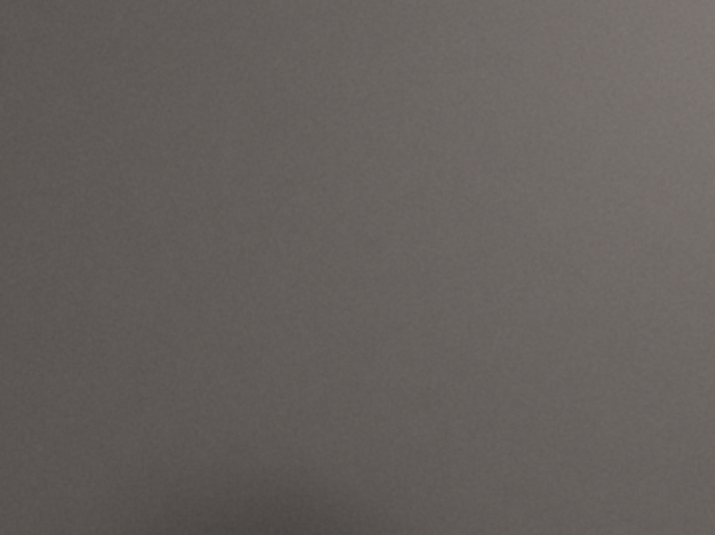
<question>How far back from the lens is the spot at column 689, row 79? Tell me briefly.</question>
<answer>Depth: 17 cm.</answer>
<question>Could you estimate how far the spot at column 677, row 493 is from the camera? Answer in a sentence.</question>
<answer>It's 18.3 cm away.</answer>
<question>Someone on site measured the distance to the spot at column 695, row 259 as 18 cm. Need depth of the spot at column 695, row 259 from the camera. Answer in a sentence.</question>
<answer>It's 18 cm.</answer>
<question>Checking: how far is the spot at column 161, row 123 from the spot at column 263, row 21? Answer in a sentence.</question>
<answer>It comes to 3.2 cm.</answer>
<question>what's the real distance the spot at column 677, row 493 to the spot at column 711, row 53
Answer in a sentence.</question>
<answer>I get 10.6 cm.</answer>
